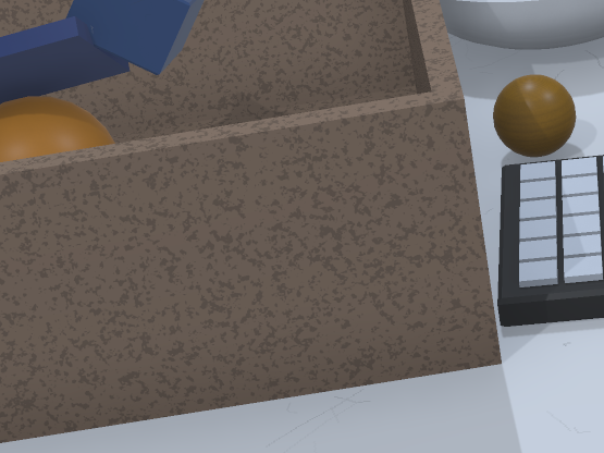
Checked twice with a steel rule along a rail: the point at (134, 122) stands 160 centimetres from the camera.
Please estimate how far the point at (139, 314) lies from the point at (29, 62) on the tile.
21.2 centimetres
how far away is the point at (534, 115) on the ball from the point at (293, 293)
28.9 centimetres
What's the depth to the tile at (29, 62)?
134.8 centimetres
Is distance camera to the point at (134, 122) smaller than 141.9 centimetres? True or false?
false
